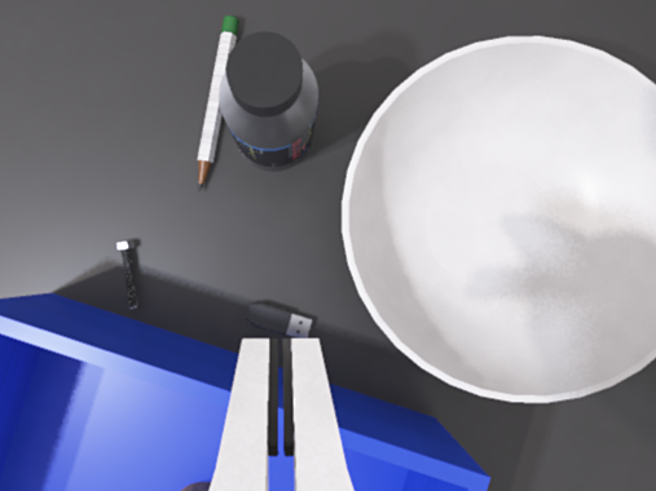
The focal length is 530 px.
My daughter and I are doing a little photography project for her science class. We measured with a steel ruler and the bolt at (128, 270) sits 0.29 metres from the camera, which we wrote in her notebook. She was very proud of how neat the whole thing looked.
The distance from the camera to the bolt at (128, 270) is 0.29 metres.
